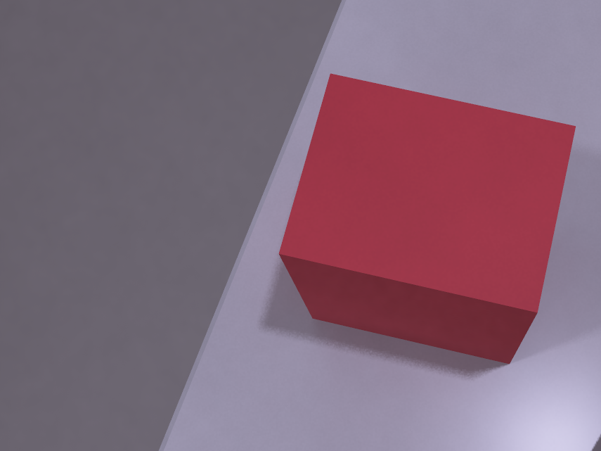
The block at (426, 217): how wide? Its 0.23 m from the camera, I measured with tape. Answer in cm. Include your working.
Distance from the camera ~ 23.0 cm (from the question)
Edge pixels: (296, 192), (550, 246)
Size in pixels = sqrt((550 - 296)**2 + (246 - 192)**2) = 260 px
Focal length ~ 950 px
Physical size = distance from the camera * size in pixels / focal length = 23.0 * 260 / 950 = 6.3 cm
